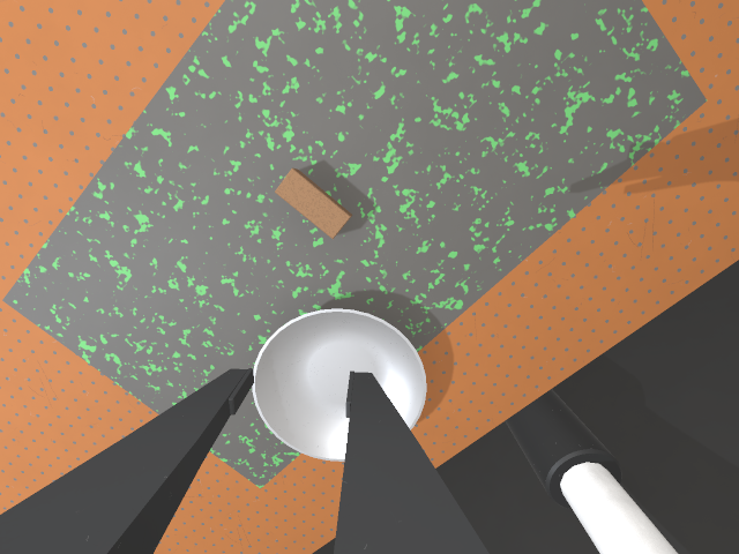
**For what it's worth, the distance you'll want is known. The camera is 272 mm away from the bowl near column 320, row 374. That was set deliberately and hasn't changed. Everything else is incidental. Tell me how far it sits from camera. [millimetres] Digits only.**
272

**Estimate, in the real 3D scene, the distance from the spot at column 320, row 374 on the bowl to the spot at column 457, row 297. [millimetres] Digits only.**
131

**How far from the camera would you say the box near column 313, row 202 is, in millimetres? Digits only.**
217

